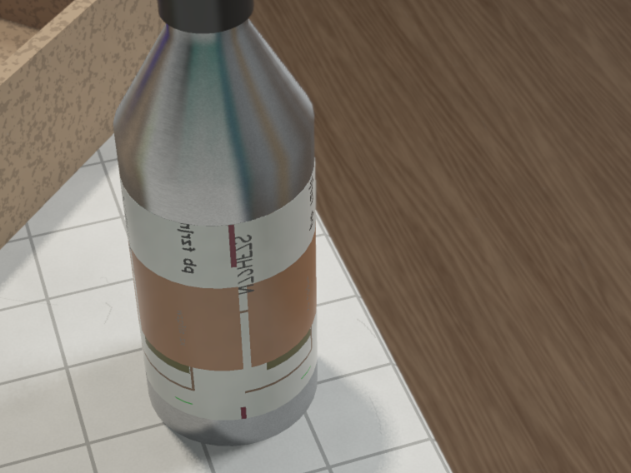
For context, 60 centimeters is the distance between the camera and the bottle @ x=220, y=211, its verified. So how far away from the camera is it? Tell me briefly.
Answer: No need to estimate: it's 60 centimeters.
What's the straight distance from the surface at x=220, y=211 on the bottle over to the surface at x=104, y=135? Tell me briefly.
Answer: 31 centimeters
